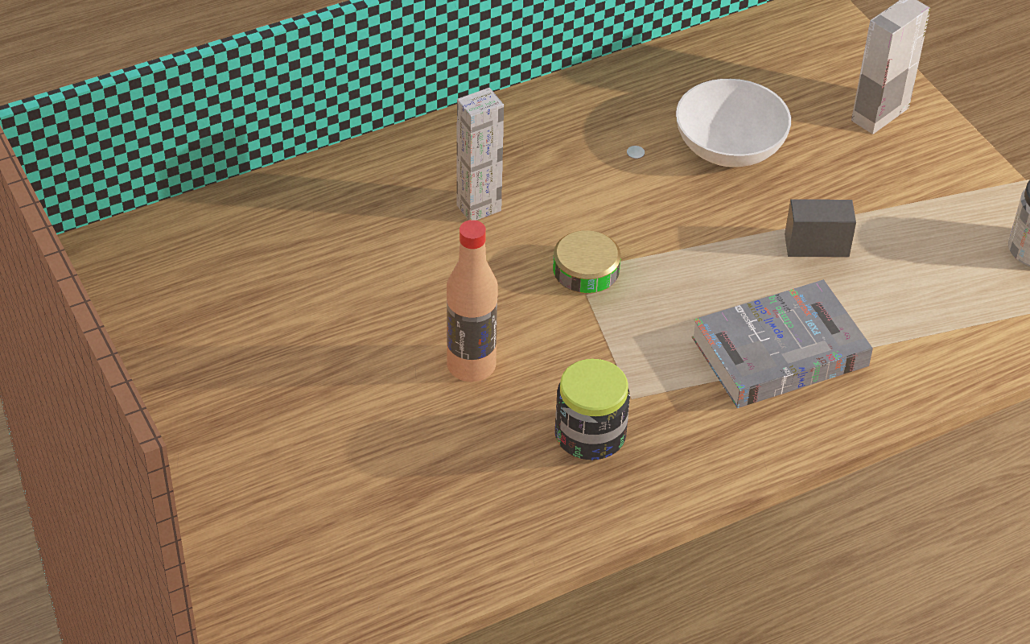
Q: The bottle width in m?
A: 0.06 m
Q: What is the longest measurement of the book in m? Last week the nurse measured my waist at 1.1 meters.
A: 0.19 m
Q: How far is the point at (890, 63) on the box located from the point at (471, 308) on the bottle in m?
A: 0.72 m
